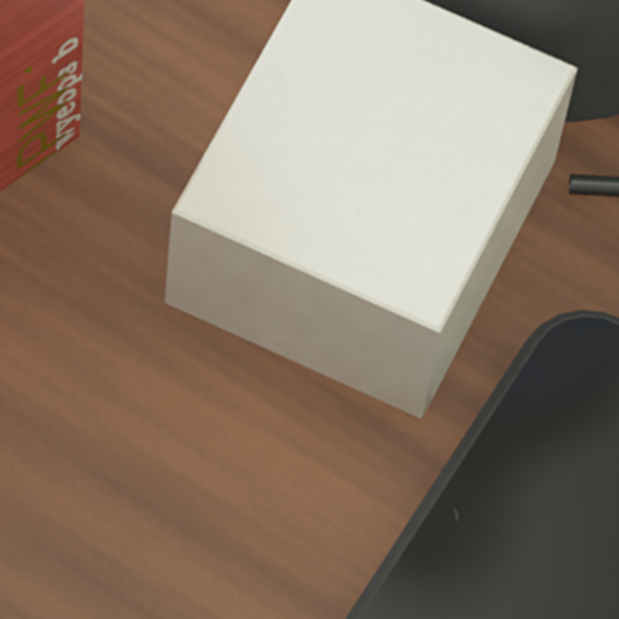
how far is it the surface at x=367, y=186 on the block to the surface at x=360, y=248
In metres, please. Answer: 0.01
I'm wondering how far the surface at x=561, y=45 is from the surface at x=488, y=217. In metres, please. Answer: 0.035
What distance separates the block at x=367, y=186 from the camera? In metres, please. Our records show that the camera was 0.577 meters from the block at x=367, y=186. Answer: 0.577
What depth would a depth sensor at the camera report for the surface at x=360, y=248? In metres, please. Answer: 0.572
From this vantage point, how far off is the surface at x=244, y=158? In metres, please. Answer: 0.578
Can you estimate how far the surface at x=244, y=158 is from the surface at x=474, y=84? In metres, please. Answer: 0.035
